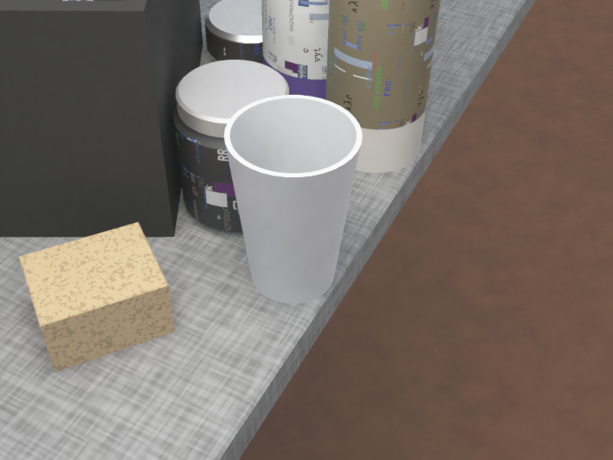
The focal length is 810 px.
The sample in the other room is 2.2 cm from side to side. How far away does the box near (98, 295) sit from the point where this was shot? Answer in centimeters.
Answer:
46
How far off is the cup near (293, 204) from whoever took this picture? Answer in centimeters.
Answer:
44.5
